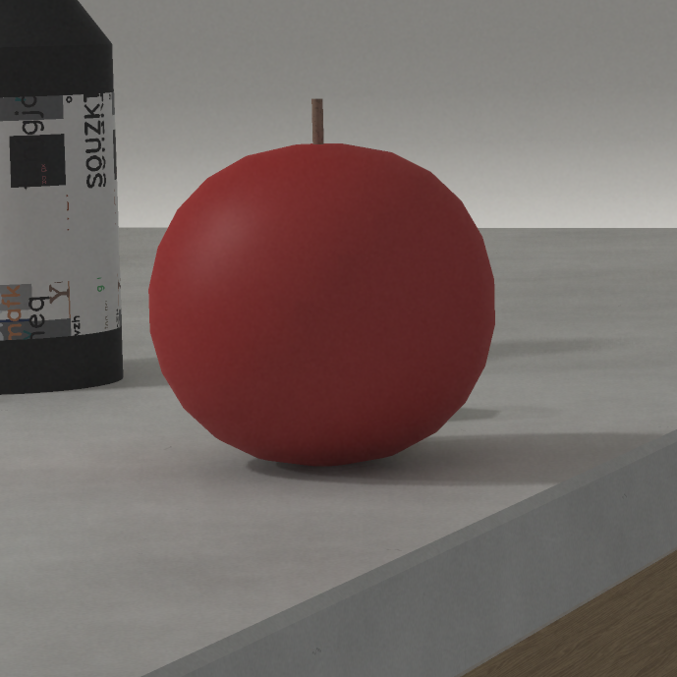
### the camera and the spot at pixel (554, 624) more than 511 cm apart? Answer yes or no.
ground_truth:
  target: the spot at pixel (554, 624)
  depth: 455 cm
No.

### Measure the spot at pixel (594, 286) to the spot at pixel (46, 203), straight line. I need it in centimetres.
It comes to 37 cm.

